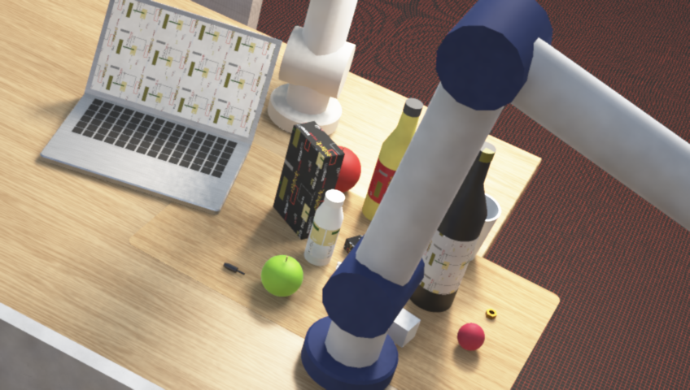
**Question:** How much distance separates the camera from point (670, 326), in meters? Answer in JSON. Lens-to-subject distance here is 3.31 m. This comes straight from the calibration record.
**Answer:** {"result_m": 3.31}

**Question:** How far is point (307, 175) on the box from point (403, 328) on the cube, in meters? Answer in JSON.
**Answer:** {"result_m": 0.29}

